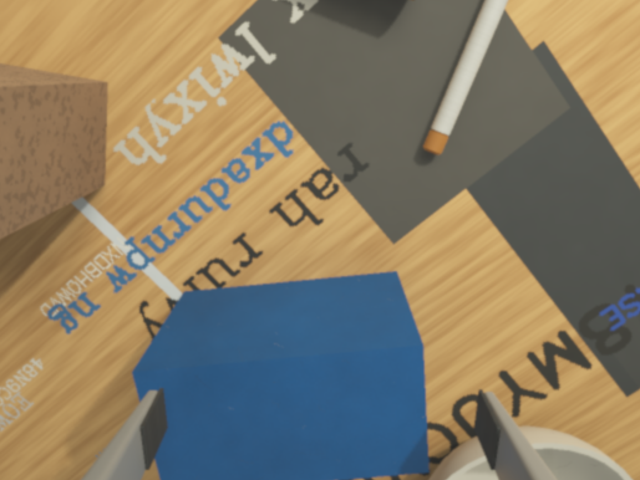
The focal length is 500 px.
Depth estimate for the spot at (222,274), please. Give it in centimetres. 25 centimeters.
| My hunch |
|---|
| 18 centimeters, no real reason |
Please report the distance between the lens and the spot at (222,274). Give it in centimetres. 25 centimeters.
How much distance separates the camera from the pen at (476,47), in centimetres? 20 centimeters.
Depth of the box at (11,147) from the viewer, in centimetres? 16 centimeters.
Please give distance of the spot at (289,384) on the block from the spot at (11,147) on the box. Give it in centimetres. 12 centimeters.
